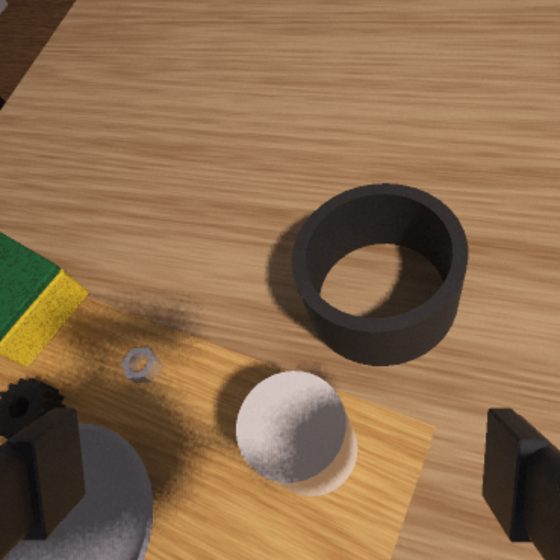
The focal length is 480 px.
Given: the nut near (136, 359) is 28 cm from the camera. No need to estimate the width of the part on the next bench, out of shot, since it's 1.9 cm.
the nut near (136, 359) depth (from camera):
28 cm
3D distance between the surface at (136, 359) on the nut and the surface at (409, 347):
16 cm
